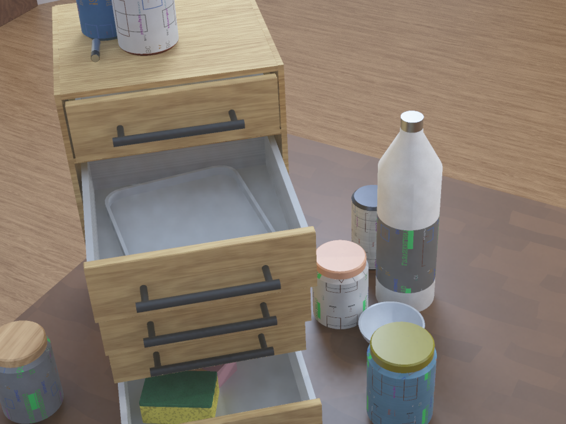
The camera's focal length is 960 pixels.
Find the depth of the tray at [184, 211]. I'd say 1182 mm.
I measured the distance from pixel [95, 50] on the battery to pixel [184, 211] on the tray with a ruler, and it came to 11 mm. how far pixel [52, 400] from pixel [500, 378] Around 602 mm, point to point.
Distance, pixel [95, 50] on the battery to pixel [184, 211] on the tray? That 11 mm doesn't fit this picture. I'd estimate 222 mm.
